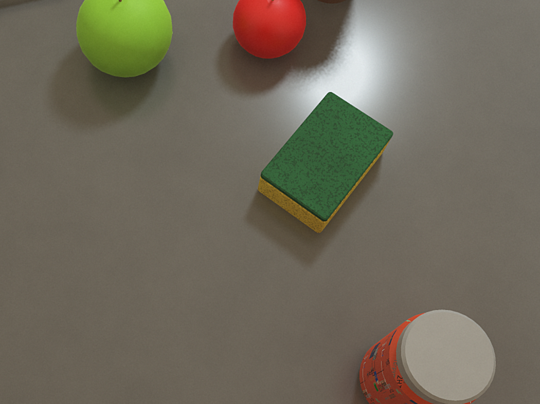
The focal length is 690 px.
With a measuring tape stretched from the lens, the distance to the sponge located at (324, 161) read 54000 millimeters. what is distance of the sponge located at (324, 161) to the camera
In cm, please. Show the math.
54000 millimeters can't be right, so I'll go by the picture.
Physical size ≈ 10.3 cm
Opposite edges: (285, 209), (361, 111)
Size in the image = sqrt((361 - 285)^2 + (209 - 111)^2) = 124 px
Depth = focal length * physical size / size in the image = 690 * 10.3 / 124 = 57.3 cm
